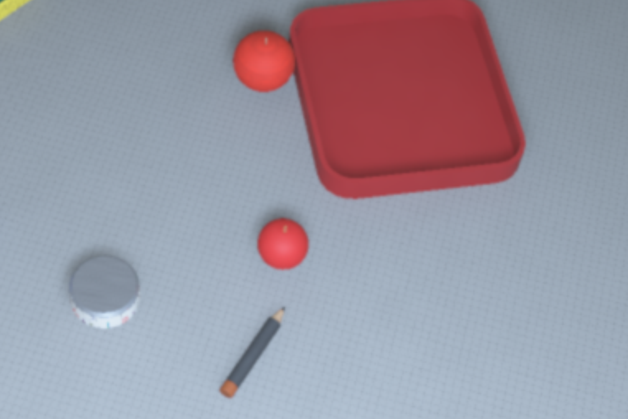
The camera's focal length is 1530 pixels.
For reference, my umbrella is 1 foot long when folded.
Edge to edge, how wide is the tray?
Approximately 0.9 feet.
